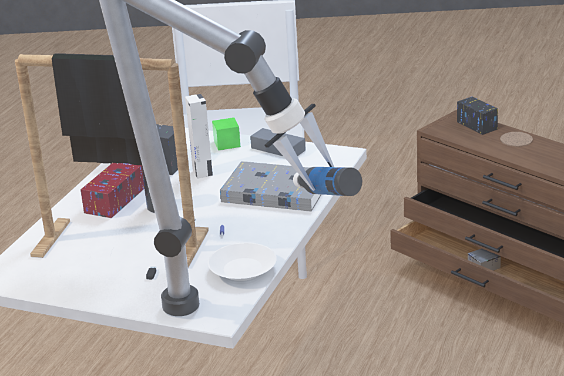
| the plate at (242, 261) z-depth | 2.61m |
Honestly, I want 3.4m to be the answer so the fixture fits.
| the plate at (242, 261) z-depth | 2.61m |
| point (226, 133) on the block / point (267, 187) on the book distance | 0.3m |
